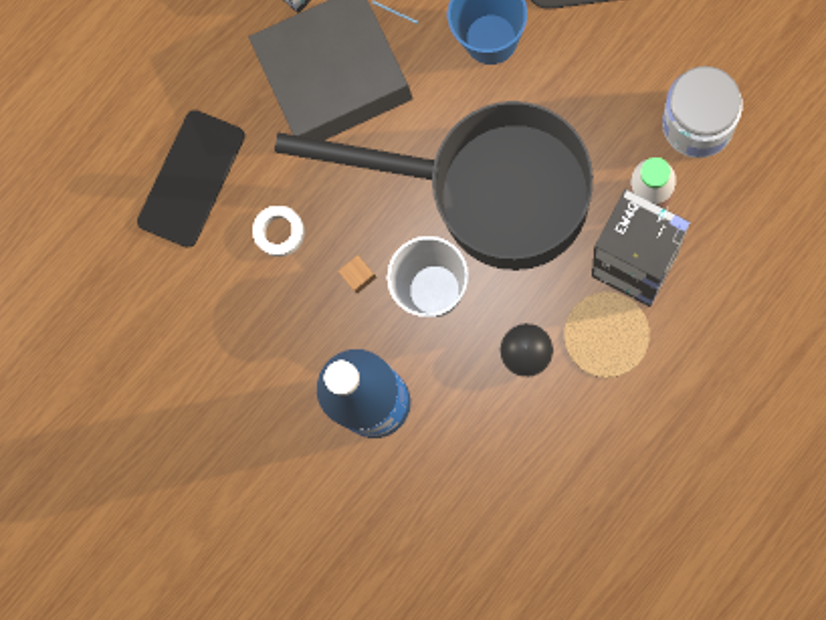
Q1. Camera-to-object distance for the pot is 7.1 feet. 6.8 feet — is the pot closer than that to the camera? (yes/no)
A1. No

